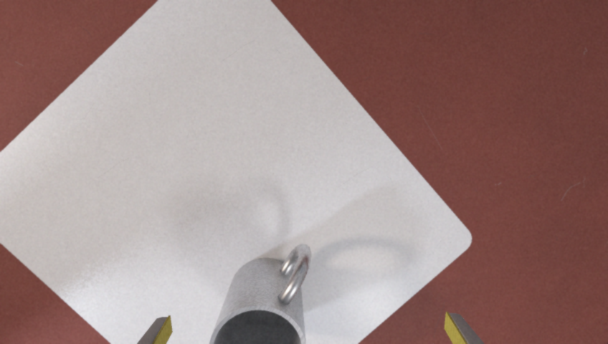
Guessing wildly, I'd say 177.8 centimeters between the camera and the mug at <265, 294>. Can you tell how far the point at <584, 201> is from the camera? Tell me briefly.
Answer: It's about 32.9 centimeters away.
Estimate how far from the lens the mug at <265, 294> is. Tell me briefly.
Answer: 24.9 centimeters, roughly.
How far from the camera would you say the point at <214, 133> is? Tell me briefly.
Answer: It's roughly 30.5 centimeters from the lens.
